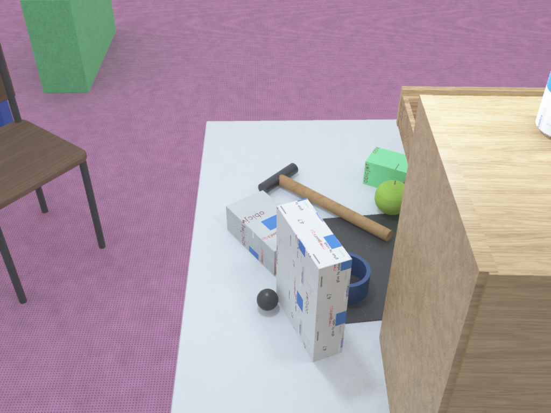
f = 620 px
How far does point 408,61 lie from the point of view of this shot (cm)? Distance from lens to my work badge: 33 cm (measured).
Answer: About 390.5cm
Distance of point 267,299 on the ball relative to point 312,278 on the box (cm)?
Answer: About 18.7cm
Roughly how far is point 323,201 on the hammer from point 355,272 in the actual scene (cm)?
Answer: About 21.2cm
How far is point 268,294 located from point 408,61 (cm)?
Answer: About 312.5cm
